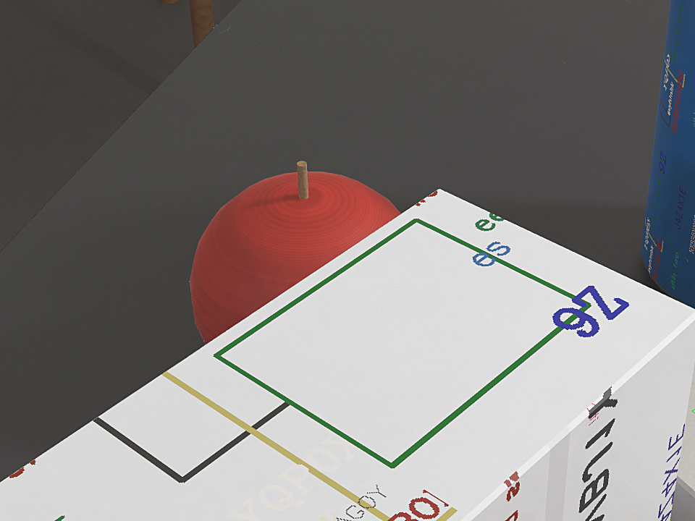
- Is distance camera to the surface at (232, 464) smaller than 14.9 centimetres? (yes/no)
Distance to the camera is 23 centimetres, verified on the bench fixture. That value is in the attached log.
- No
